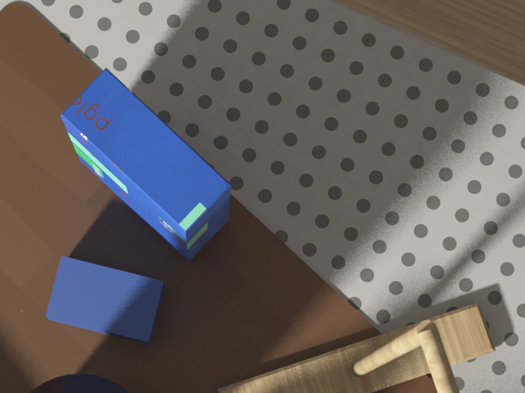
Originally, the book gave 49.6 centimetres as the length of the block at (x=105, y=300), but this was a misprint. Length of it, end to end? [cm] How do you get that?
Distance from the camera ≈ 129.0 cm
Edge pixels: (53, 287), (158, 313)
Apparent span = √((158 - 53)² + (313 - 287)²) = 108 px
Focal length ≈ 2260 px
True span = distance from the camera × apparent span / focal length = 129.0 × 108 / 2260 = 6.2 cm
